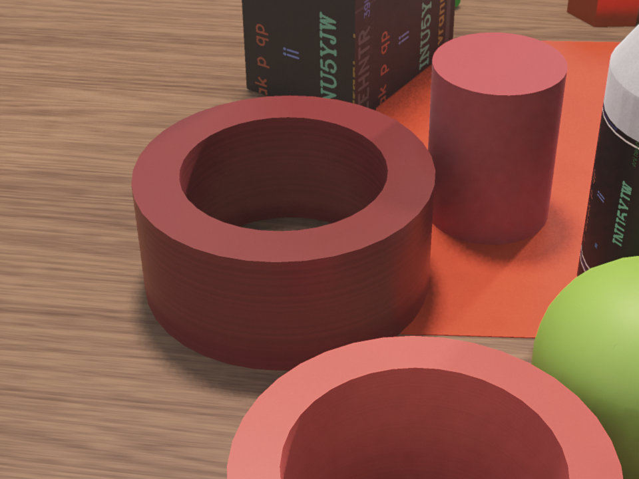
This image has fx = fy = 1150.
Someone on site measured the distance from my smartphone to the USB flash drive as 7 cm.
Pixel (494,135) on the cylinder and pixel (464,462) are 13 cm apart.
